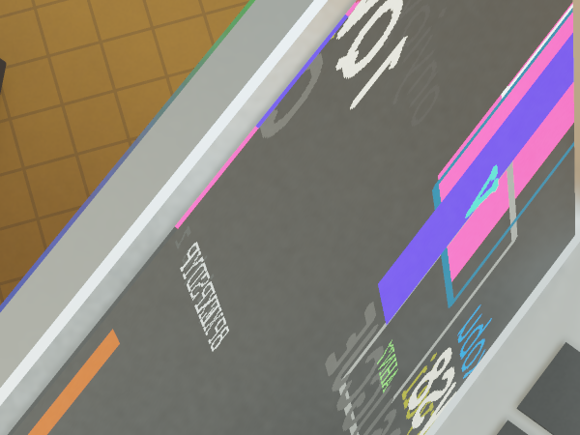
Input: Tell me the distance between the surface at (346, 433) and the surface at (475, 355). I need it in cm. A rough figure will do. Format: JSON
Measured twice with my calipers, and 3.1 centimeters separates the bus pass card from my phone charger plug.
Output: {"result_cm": 5}
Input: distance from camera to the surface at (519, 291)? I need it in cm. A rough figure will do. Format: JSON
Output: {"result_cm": 49}
